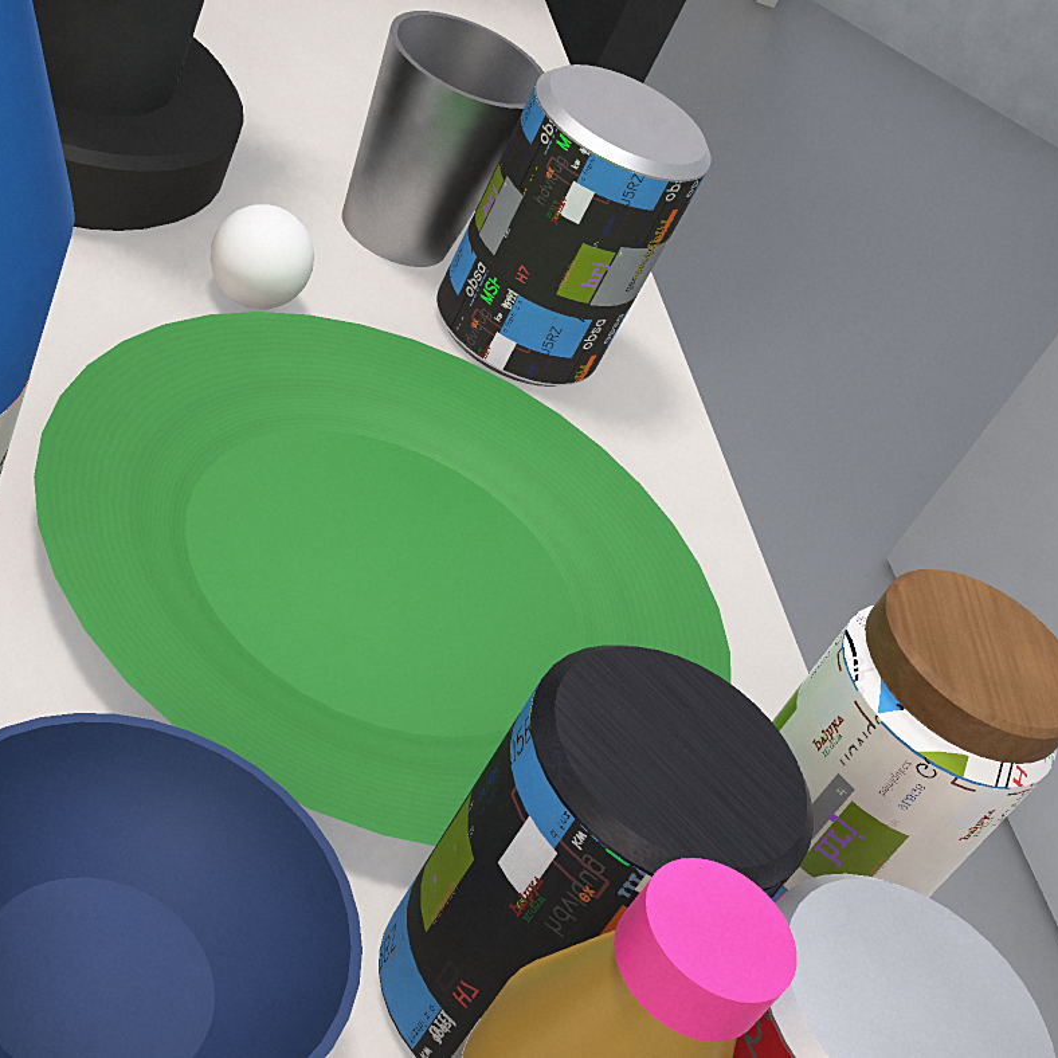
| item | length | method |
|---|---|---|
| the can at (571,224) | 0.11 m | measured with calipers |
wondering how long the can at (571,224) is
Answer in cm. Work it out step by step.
Actual size = 11.0 cm, as given
Answer: 11.0 cm
